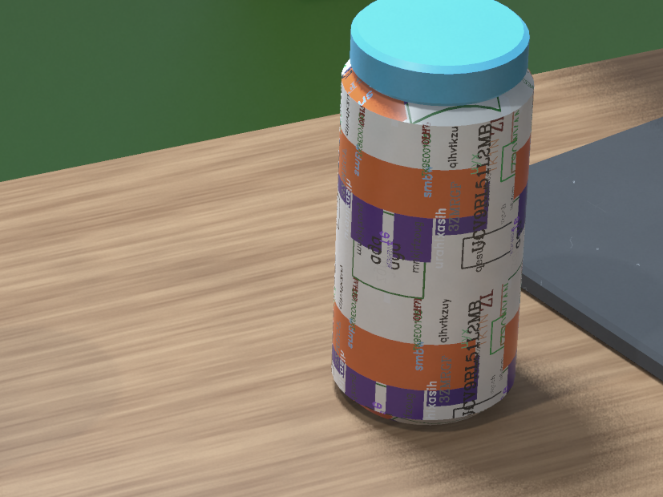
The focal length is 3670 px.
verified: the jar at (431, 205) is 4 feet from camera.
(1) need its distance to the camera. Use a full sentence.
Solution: The distance from the camera to the jar at (431, 205) is 4 feet.
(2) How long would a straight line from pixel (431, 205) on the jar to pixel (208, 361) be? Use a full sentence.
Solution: A string stretched from pixel (431, 205) on the jar to pixel (208, 361) would measure 0.4 feet.
